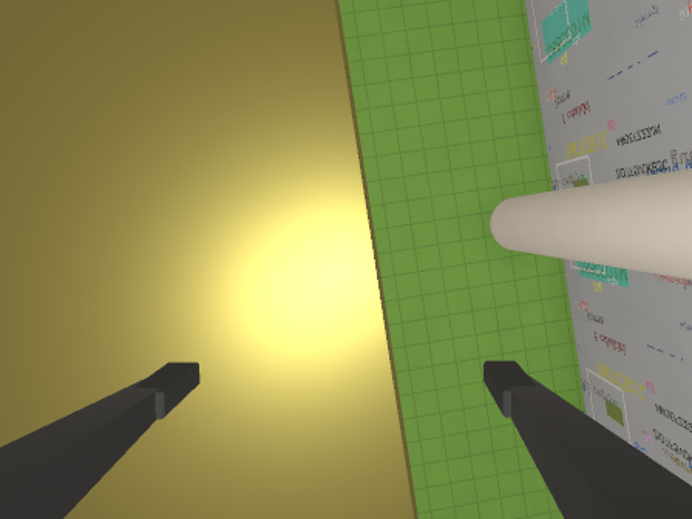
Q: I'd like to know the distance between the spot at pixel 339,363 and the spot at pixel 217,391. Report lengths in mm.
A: 54
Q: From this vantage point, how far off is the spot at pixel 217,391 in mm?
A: 228
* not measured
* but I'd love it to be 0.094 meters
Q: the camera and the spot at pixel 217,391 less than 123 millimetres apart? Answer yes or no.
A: no
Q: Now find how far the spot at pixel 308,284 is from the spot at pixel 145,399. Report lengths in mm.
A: 99
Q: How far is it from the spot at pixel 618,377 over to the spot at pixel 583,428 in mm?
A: 709
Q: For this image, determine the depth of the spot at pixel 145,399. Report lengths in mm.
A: 135
